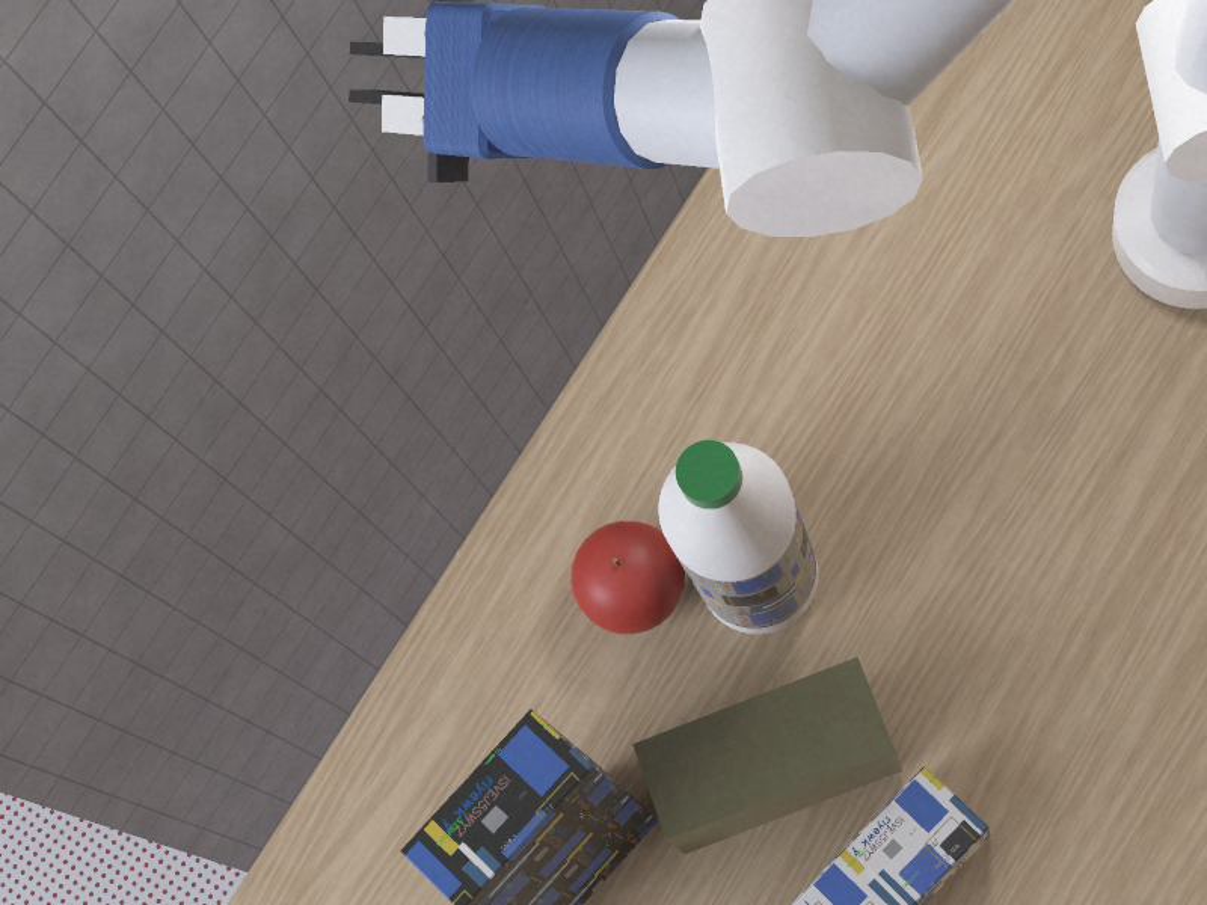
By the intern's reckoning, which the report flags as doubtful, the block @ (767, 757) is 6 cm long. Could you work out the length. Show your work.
Distance from the camera ~ 110.6 cm
Endpoints: (653, 800), (880, 713)
Apparent size = sqrt((880 - 653)**2 + (800 - 713)**2) = 243 px
Focal length ~ 2170 px
True size = distance from the camera * apparent size / focal length = 110.6 * 243 / 2170 = 12.4 cm
